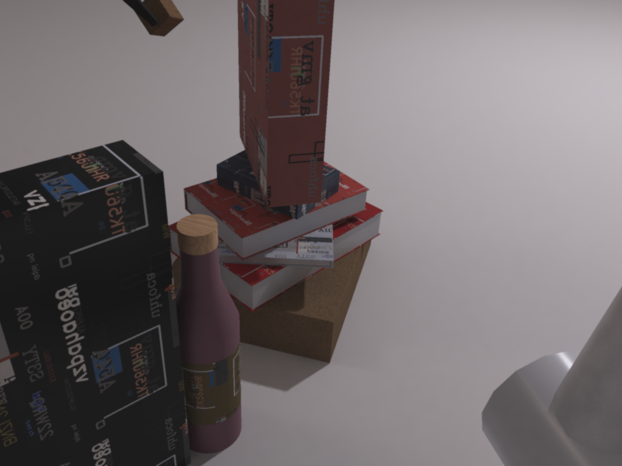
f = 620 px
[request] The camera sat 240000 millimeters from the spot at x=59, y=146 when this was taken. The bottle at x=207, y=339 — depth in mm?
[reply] 493 millimeters
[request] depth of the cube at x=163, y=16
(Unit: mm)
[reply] 669 millimeters
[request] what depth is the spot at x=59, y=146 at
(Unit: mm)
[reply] Roughly 1054 millimeters. The 240000 millimeters figure must have the wrong number or unit.
